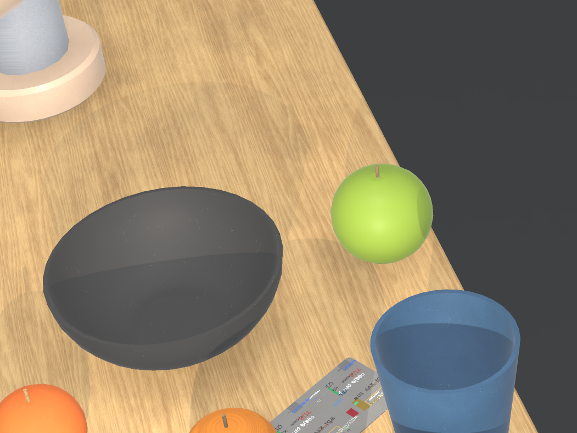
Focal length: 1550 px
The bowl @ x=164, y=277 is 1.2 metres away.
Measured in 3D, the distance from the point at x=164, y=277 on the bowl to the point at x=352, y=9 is 2.098 metres.
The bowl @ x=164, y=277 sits 1.2 metres from the camera.
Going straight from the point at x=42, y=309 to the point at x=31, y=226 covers 0.106 metres.
